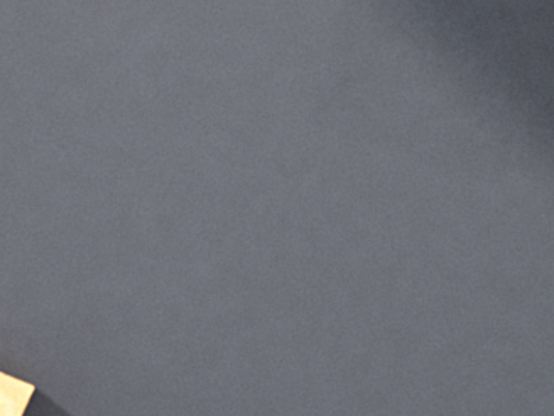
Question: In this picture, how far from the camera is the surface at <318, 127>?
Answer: 0.192 metres, roughly.

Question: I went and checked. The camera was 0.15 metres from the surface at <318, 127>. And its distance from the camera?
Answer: 0.15 metres from the camera.

